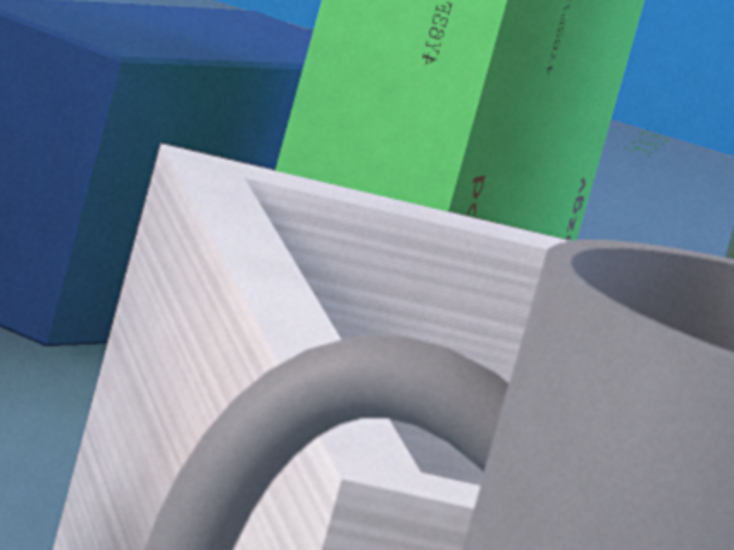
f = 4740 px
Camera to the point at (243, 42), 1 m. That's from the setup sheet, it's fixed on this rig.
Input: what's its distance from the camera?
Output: 1 m
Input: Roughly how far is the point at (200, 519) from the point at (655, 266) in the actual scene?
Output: Approximately 0.063 m
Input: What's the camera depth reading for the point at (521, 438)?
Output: Approximately 0.534 m
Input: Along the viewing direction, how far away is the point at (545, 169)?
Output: Approximately 0.949 m
